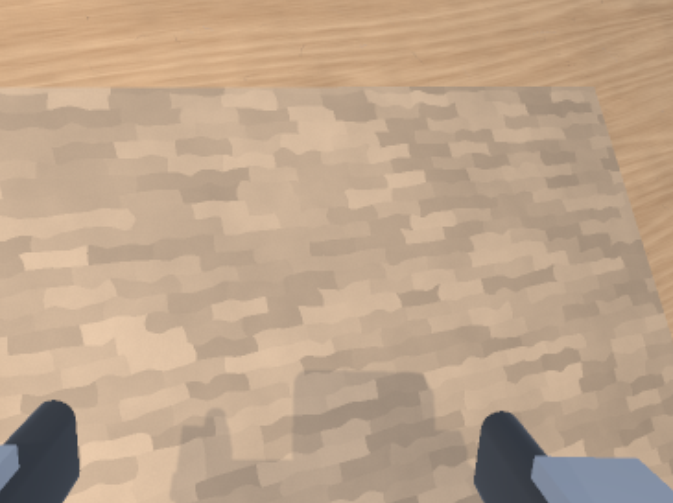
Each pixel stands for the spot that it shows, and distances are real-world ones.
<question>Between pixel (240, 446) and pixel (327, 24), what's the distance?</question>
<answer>25.1 centimetres</answer>
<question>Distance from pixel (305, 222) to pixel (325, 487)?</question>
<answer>13.7 centimetres</answer>
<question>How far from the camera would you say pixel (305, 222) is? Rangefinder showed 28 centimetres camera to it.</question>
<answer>28 centimetres</answer>
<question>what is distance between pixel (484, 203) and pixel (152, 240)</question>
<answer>20.1 centimetres</answer>
